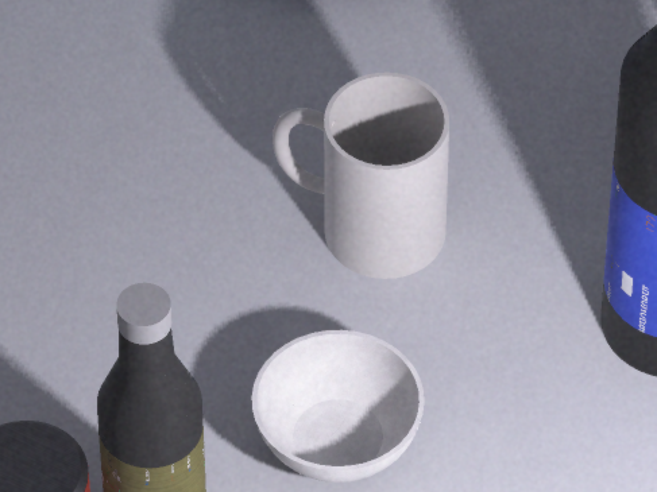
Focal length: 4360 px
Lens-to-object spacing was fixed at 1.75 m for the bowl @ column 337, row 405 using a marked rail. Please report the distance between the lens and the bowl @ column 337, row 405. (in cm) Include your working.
Distance from the camera = 175.0 cm (from the question)
No estimate is needed, so the answer is 175.0 cm.
